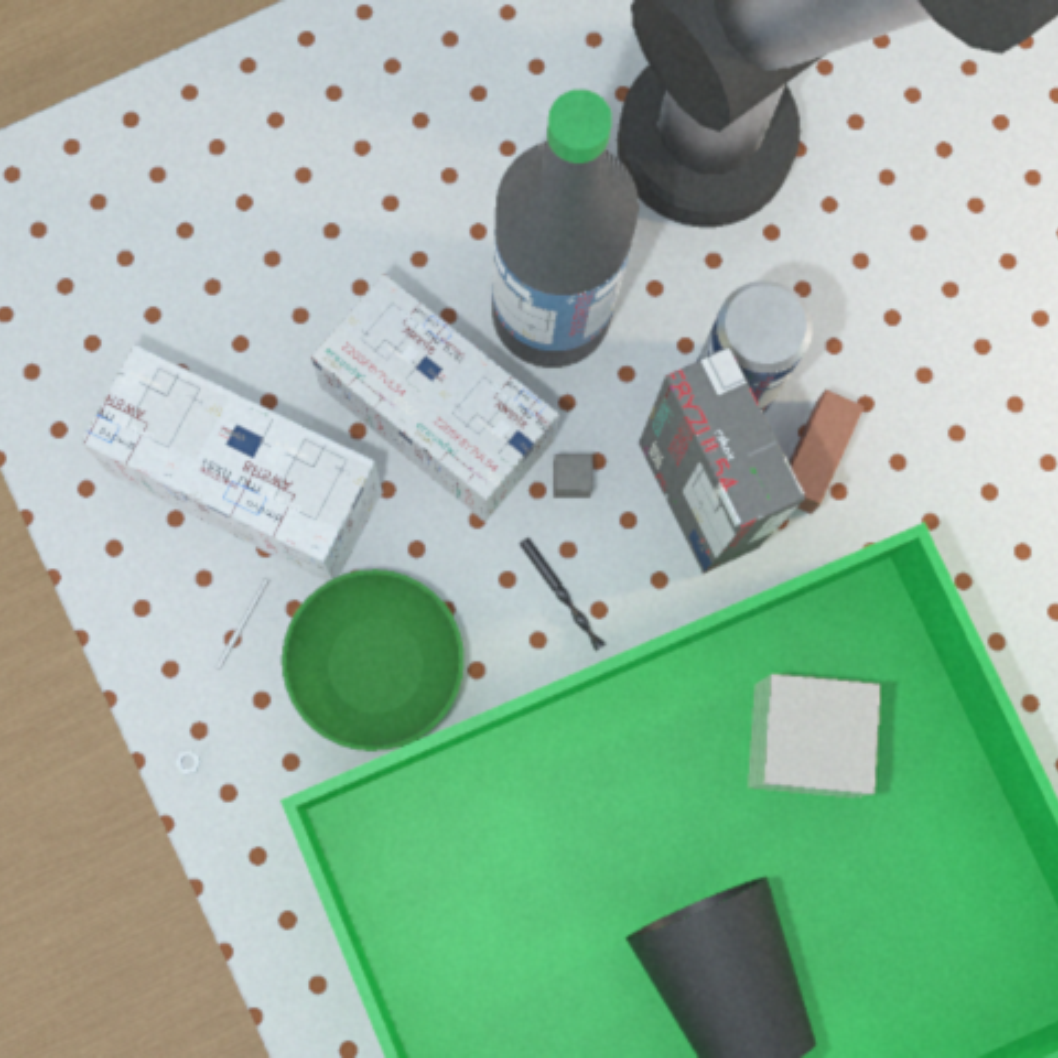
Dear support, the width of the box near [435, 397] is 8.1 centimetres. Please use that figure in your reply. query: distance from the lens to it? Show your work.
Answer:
True size ≈ 8.1 cm (your figure)
Edges: (393, 446), (475, 346)
Size in pixels = √((475 - 393)² + (446 - 346)²) = 129 px
Focal length ≈ 1830 px
Depth = focal length · true size / size in pixels = 1830 · 8.1 / 129 = 114.9 cm
